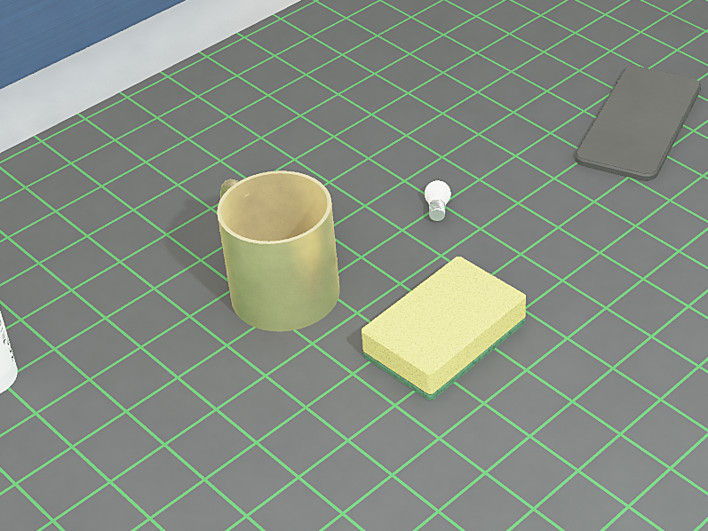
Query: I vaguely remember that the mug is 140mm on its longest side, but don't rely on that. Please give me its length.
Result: 126mm.
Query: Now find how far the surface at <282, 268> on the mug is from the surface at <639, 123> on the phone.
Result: 396mm.
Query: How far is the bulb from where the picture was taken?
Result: 1278mm.
